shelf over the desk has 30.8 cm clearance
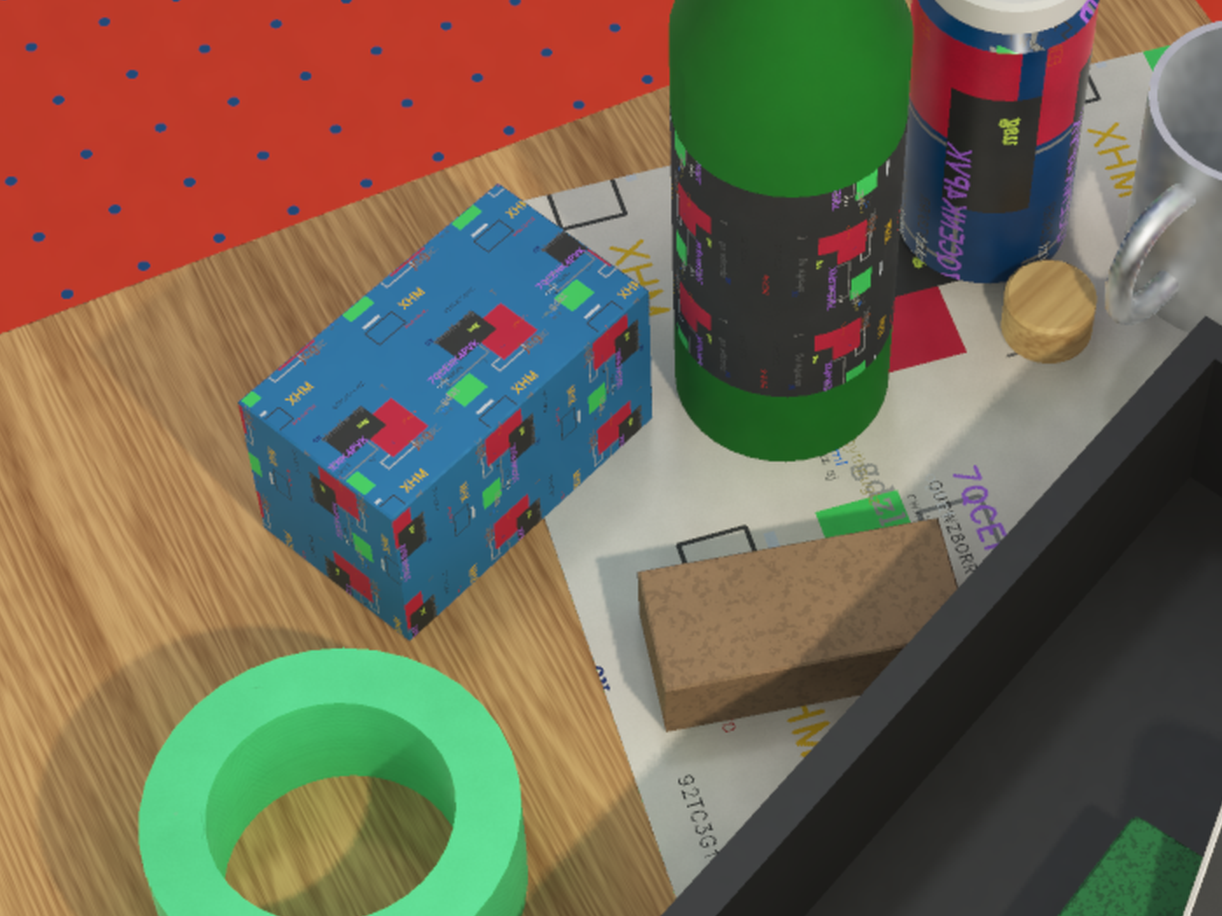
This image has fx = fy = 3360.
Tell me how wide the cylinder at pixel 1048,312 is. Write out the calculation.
Depth ≈ 119.4 cm
Edges: (1002, 312), (1095, 312)
Size in the image = 1095 − 1002 = 93 px
True size = depth × size in the image ÷ focal length = 119.4 × 93 ÷ 3360 = 3.3 cm
